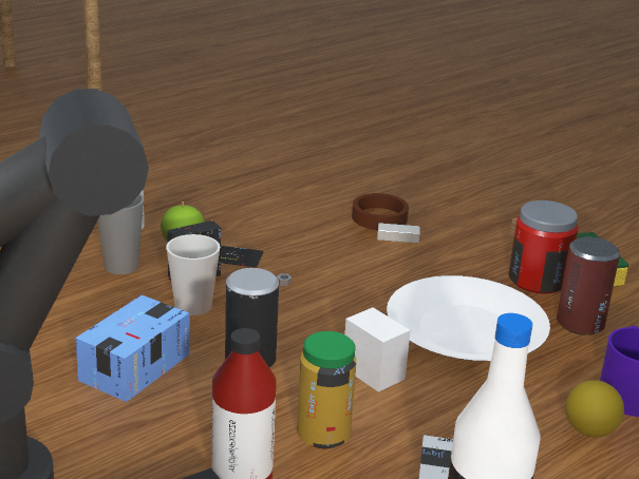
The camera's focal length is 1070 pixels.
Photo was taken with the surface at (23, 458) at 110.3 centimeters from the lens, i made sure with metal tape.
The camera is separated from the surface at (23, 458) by 110.3 centimeters.
